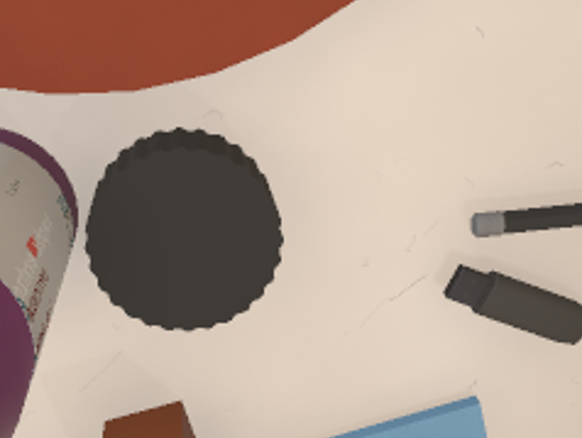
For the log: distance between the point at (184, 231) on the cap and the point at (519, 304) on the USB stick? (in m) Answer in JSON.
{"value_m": 0.12}
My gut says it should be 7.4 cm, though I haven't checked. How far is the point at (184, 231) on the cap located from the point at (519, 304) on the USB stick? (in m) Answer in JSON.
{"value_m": 0.12}
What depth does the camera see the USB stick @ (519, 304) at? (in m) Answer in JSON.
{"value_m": 0.267}
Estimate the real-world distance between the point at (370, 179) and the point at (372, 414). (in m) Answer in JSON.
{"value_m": 0.094}
